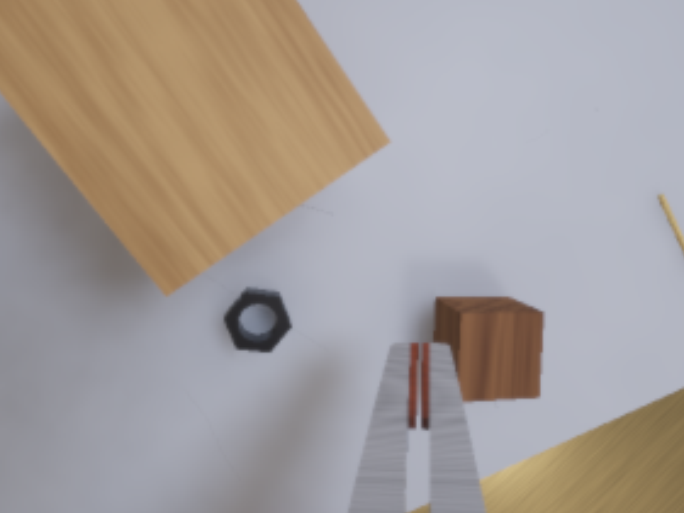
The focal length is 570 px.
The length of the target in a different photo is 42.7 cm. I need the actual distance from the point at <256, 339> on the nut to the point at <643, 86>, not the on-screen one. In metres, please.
0.178 m.
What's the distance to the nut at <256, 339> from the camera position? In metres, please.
0.198 m.
